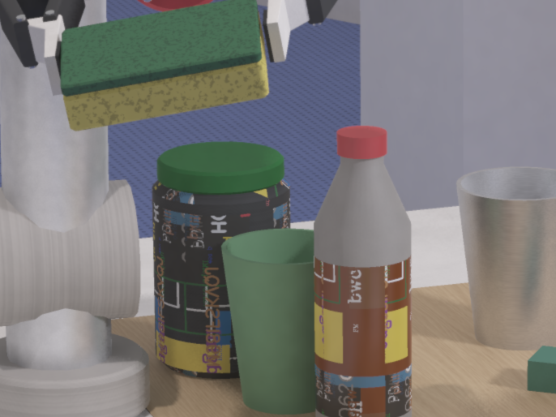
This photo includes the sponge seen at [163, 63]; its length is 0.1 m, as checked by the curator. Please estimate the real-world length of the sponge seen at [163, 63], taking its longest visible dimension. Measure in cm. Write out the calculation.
Actual size = 10.0 cm, as given
Answer: 10.0 cm
